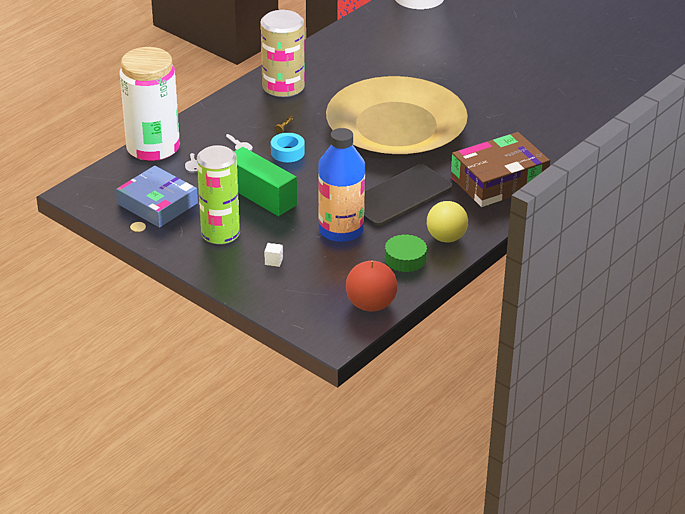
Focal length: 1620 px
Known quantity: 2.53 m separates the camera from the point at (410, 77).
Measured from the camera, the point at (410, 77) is 2.53 m away.
